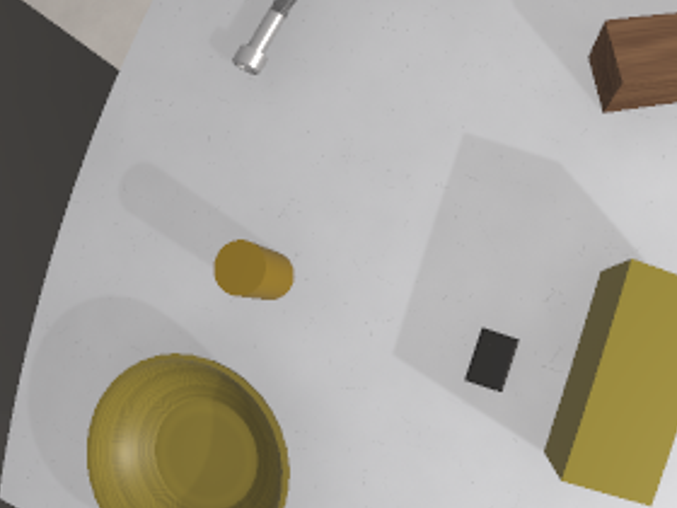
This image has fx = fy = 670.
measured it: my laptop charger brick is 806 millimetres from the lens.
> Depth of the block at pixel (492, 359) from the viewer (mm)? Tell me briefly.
Close to 342 millimetres.
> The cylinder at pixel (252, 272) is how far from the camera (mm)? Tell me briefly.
Looks like 326 millimetres.
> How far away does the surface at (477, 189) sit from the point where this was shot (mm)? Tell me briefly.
363 millimetres, roughly.
